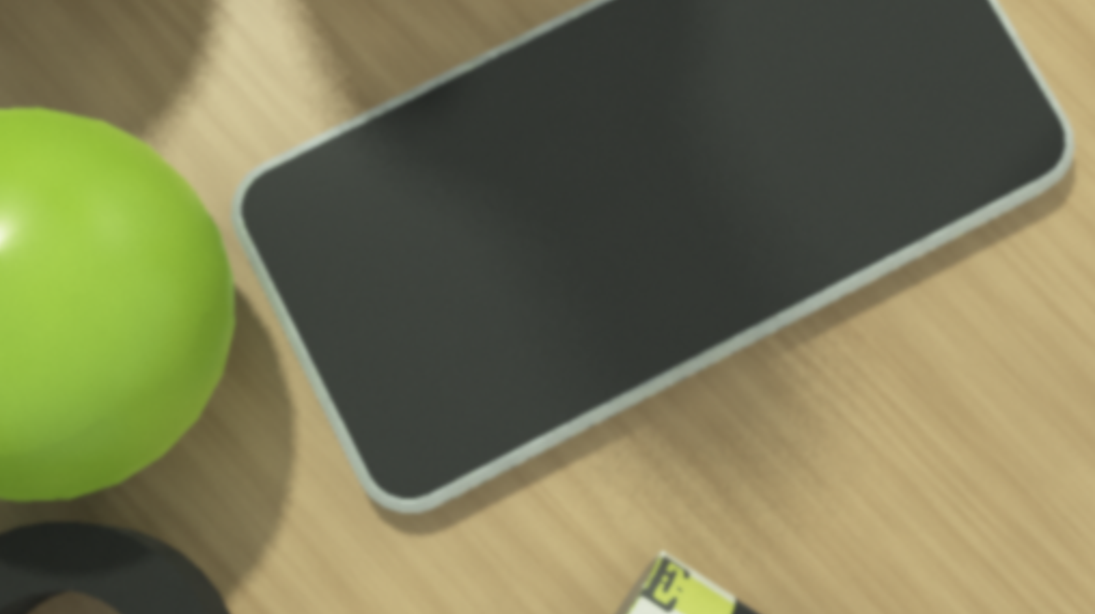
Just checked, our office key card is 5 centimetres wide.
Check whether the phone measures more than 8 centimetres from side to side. no
